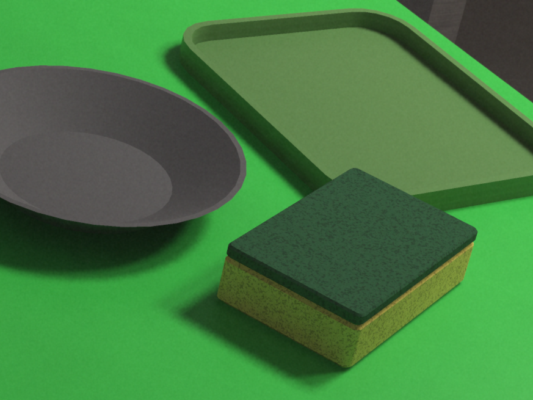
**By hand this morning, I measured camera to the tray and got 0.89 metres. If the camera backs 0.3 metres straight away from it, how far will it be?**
1.19 metres

